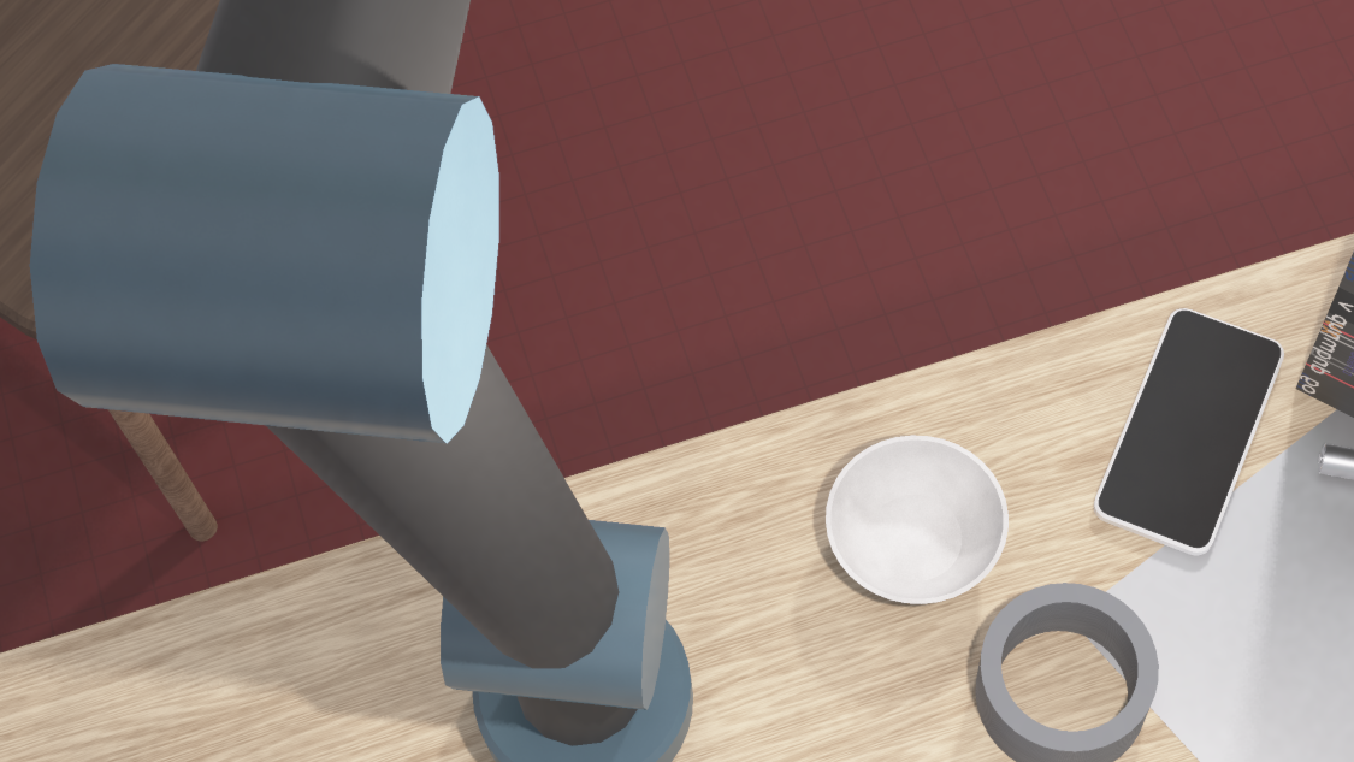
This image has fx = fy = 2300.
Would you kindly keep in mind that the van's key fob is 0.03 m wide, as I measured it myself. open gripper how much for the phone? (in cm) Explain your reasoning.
Depth ≈ 138.5 cm
Edges: (1132, 408), (1245, 452)
Apparent span = √((1245 - 1132)² + (452 - 408)²) = 121 px
Real span = depth × apparent span / focal length = 138.5 × 121 / 2300 = 7.3 cm
